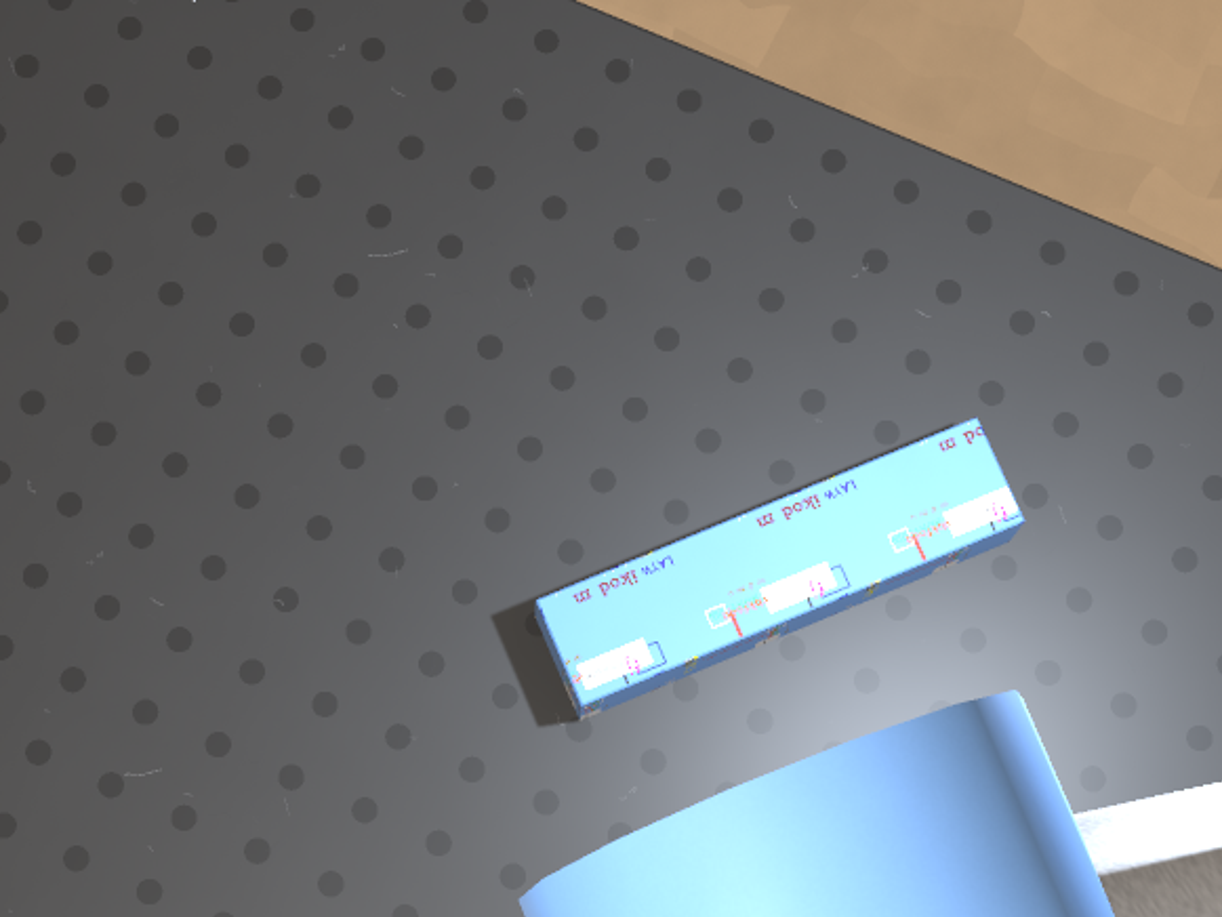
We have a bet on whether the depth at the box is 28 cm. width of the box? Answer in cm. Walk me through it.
Depth ≈ 108.9 cm
Endpoints: (755, 510), (803, 625)
Apparent size = sqrt((803 - 755)^2 + (625 - 510)^2) = 125 px
Focal length ≈ 2940 px
True size = depth * apparent size / focal length = 108.9 * 125 / 2940 = 4.6 cm
